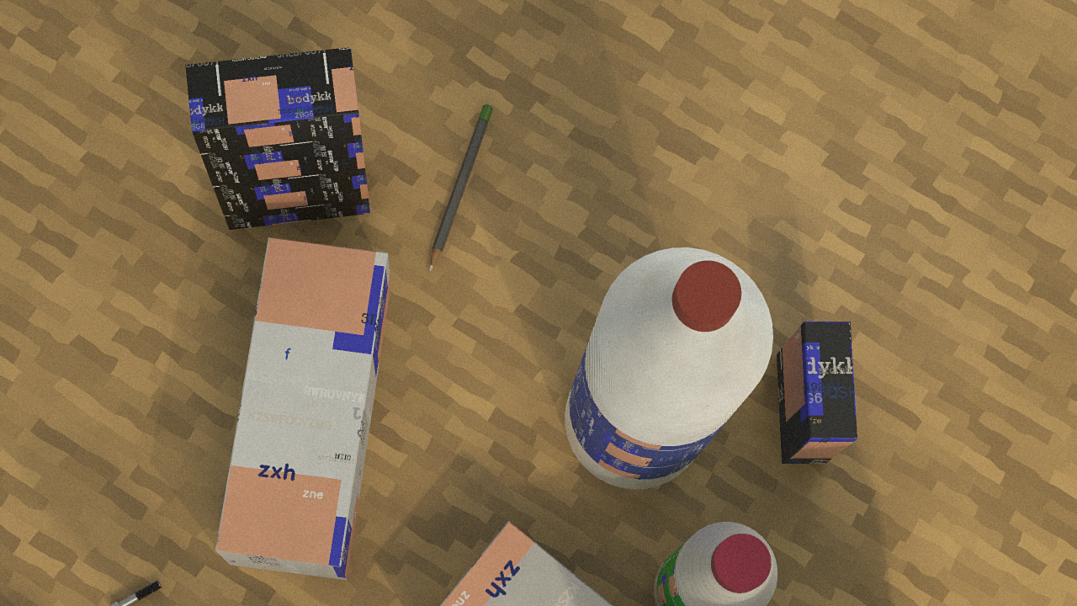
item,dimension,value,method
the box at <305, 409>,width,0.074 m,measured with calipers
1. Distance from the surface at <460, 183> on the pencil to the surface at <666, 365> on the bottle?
I get 0.322 m.
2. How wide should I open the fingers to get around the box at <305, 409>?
0.074 m wide.
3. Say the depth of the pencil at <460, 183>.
1.133 m.
